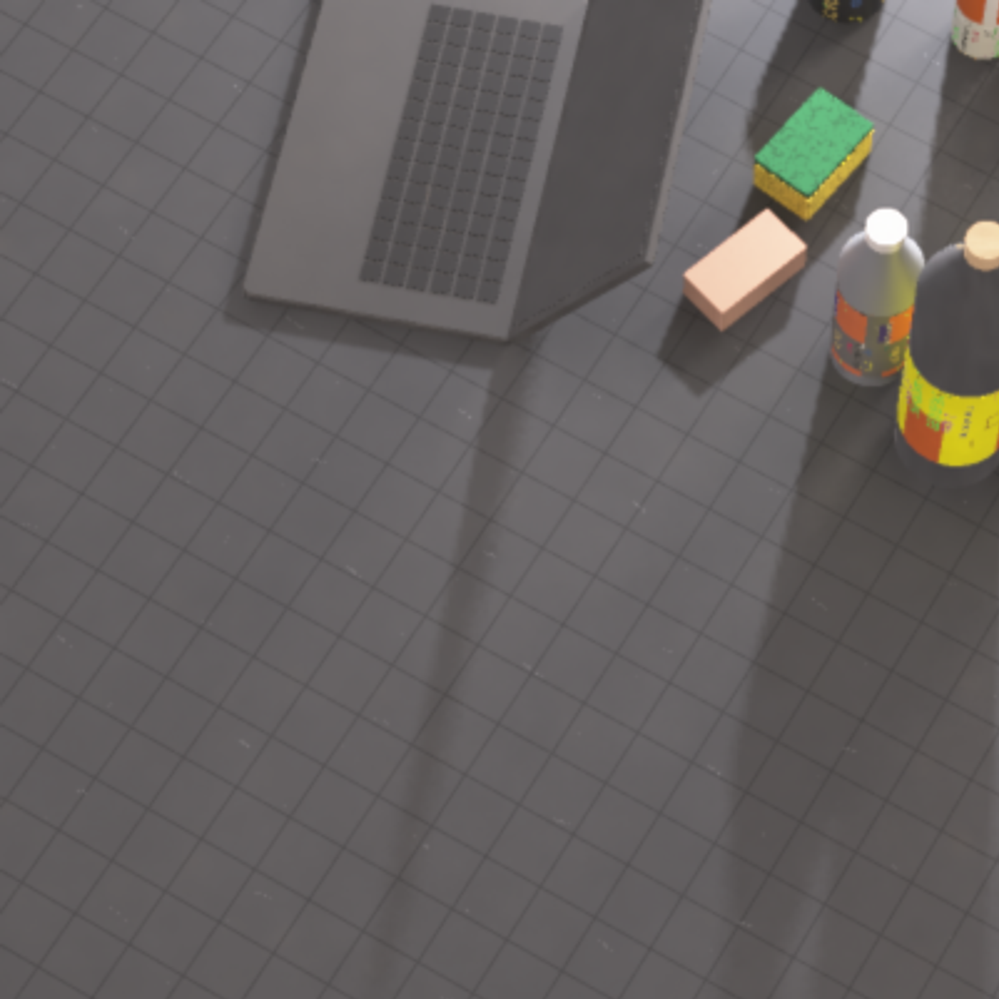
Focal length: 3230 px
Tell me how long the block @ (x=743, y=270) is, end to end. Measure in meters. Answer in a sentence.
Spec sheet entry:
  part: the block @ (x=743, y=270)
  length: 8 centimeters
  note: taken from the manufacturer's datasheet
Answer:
The longest visible dimension of the block @ (x=743, y=270) is 0.08 m.
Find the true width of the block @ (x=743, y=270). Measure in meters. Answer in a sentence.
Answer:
The block @ (x=743, y=270) measures 0.04 m across.
